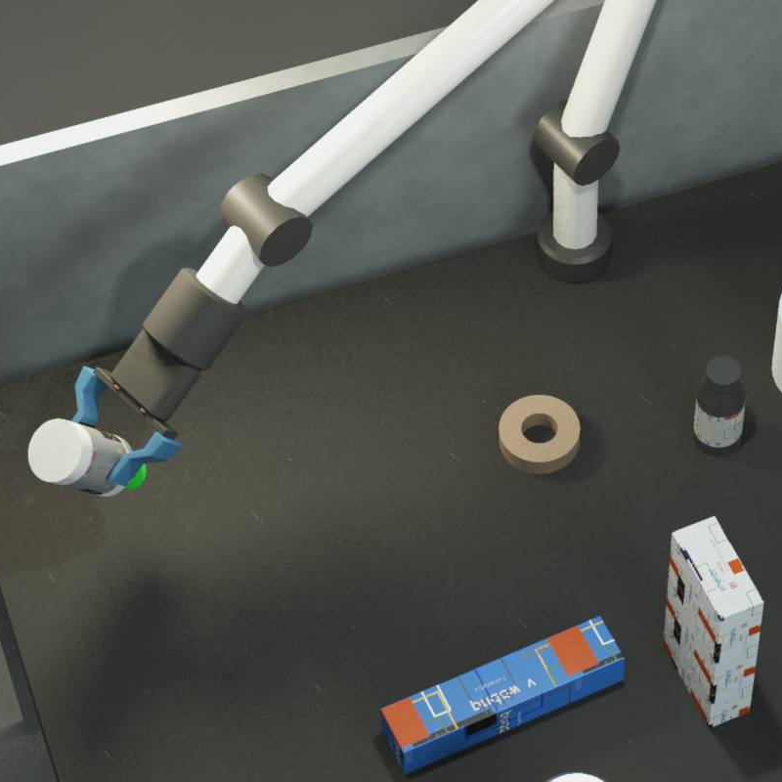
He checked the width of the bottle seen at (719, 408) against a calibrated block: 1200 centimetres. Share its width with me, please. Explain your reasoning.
1200 centimetres can't be right, so I'll go by the picture.
Distance from the camera ≈ 251.7 cm
Edges: (696, 404), (744, 408)
Apparent span = √((744 − 696)² + (408 − 404)²) = 48 px
Focal length ≈ 2930 px
Physical span = distance from the camera × apparent span ÷ focal length = 251.7 × 48 ÷ 2930 = 4.1 cm
